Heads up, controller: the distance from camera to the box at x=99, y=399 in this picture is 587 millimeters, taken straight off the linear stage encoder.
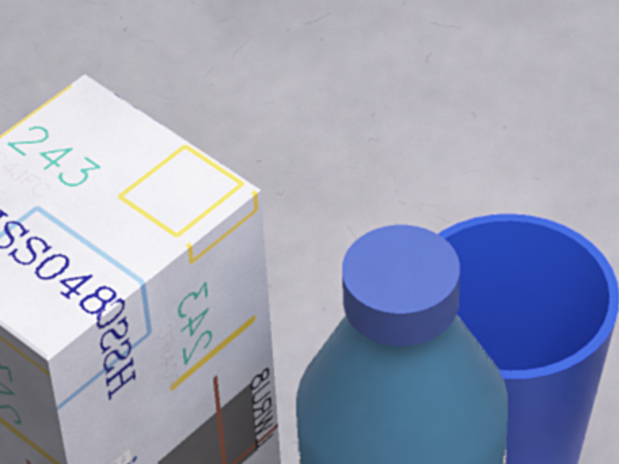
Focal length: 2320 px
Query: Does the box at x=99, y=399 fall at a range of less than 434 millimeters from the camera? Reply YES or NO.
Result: NO
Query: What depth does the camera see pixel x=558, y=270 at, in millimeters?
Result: That's 719 millimeters.
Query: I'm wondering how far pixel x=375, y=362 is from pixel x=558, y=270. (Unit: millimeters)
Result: 139 millimeters
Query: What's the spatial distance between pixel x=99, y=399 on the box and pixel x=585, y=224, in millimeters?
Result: 299 millimeters
